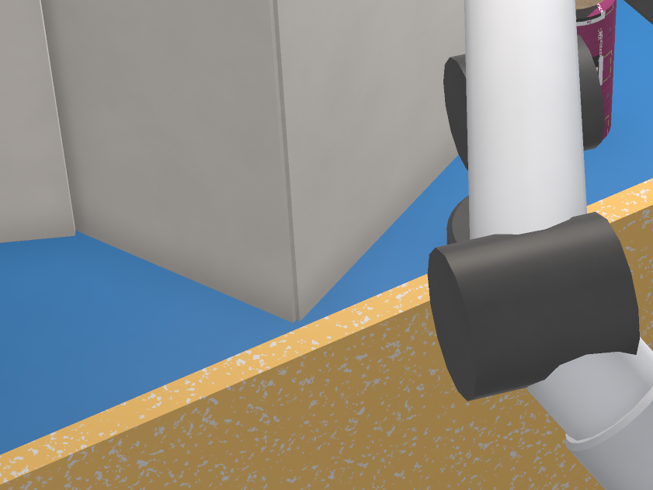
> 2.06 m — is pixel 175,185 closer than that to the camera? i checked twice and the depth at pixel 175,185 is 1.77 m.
Yes.
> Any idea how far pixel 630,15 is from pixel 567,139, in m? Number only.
0.74
